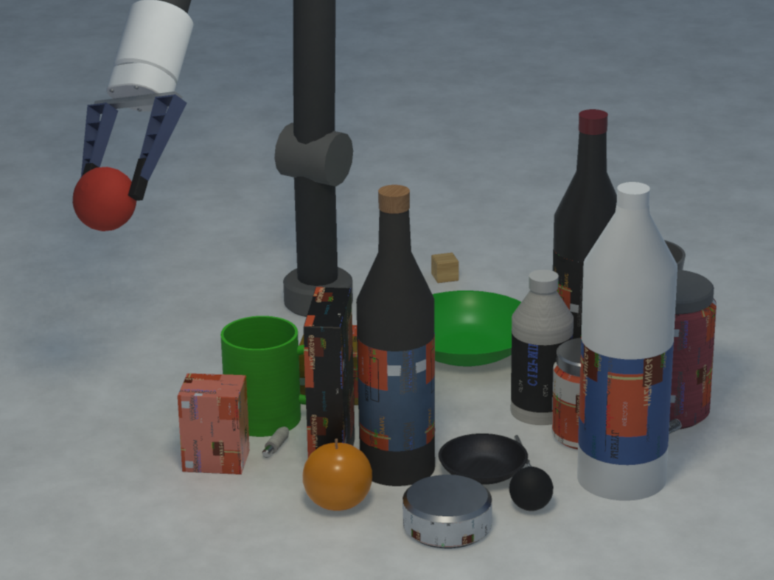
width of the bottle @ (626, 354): 9 cm
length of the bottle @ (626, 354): 32 cm
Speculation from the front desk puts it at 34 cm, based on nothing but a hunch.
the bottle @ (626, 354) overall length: 32 cm
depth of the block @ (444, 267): 243 cm
